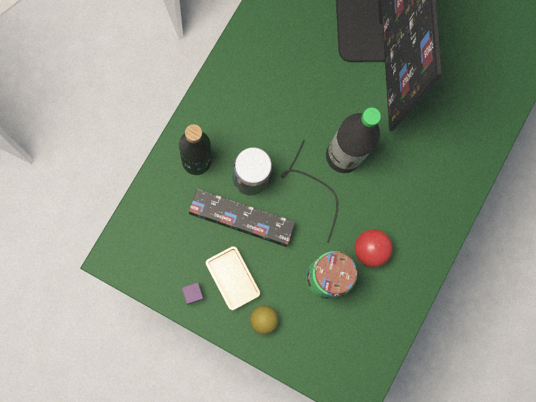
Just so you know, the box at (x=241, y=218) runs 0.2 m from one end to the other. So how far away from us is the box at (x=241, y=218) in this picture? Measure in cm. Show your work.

Physical size = 20.0 cm (your figure)
Opposite edges: (192, 201), (291, 234)
Size in pixels = sqrt((291 - 192)^2 + (234 - 201)^2) = 104 px
Focal length ≈ 790 px
Distance from the camera = focal length * physical size / size in pixels = 790 * 20.0 / 104 = 151.9 cm
